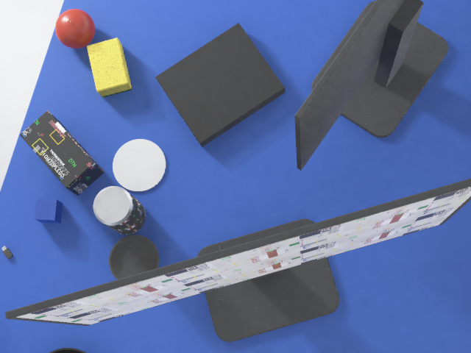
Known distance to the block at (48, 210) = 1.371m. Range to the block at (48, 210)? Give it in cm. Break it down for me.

Distance = 137.1 cm, as given
So the depth is 137.1 cm.
